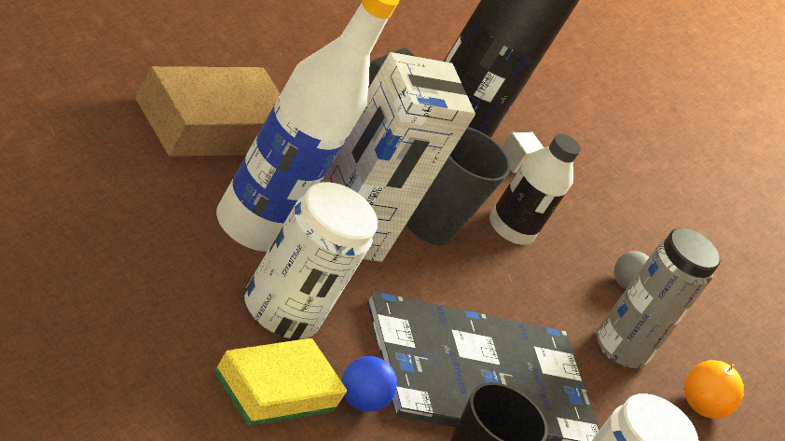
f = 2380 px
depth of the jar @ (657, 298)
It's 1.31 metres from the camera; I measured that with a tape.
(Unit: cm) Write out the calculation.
Depth ≈ 131.0 cm (your figure)
No estimate is needed, so the answer is 131.0 cm.
